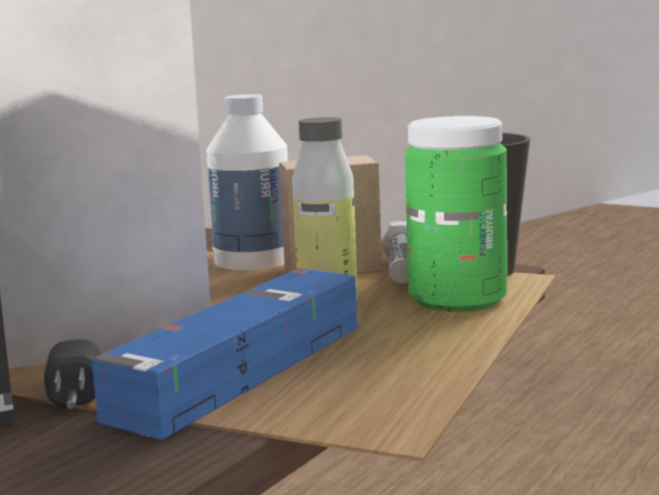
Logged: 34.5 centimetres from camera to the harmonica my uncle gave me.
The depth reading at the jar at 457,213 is 66.9 centimetres.
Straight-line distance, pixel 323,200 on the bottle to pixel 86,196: 16.5 centimetres.
